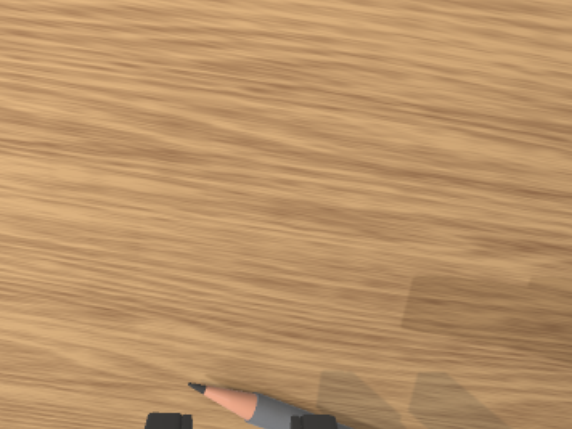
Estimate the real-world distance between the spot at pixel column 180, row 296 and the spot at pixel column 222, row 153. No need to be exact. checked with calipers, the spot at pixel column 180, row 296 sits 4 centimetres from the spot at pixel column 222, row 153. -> 4 centimetres
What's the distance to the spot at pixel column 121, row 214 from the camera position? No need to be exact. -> 12 centimetres
